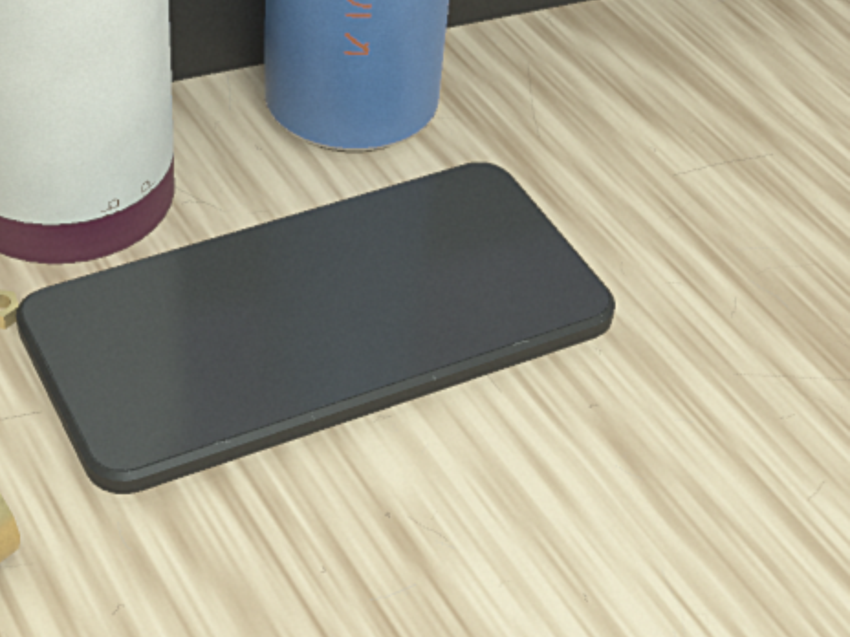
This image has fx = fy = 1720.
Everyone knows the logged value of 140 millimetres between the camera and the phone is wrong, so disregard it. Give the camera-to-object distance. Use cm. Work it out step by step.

Actual size ≈ 14.9 cm
Edge pixels: (51, 403), (562, 233)
Apparent size = √((562 - 51)² + (403 - 233)²) = 539 px
Distance = focal length × actual size / apparent size = 1720 × 14.9 / 539 = 47.5 cm
